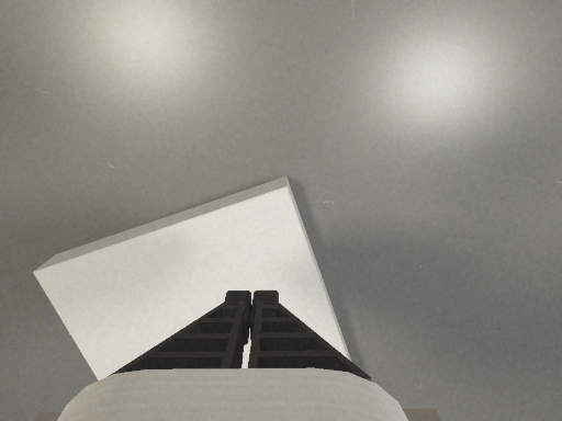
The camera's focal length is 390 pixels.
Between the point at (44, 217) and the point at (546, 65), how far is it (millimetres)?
319 mm.
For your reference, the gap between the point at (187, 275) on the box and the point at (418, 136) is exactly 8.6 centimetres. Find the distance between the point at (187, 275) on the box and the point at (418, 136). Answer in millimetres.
86 mm.
